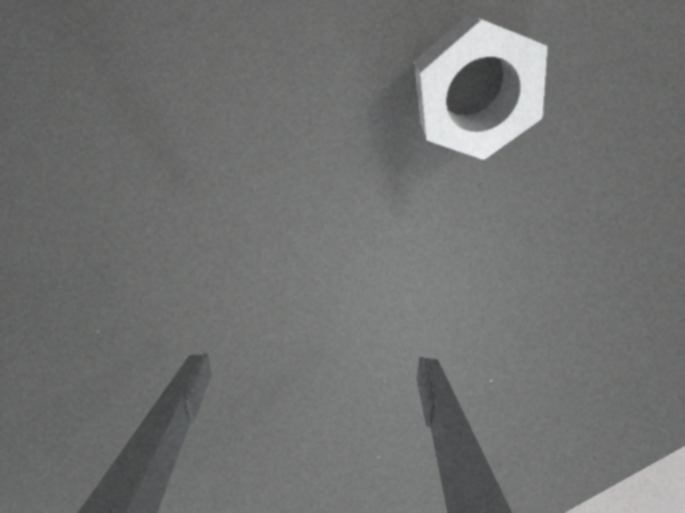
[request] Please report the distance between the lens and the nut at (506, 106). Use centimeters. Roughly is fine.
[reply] 14 centimetres.
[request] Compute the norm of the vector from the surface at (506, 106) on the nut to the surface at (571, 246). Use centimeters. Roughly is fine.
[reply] 8 centimetres.
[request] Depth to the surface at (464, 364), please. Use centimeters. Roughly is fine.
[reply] 24 centimetres.
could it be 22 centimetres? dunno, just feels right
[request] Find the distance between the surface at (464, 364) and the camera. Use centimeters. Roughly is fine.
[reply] 24 centimetres.
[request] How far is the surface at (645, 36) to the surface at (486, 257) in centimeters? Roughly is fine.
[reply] 10 centimetres.
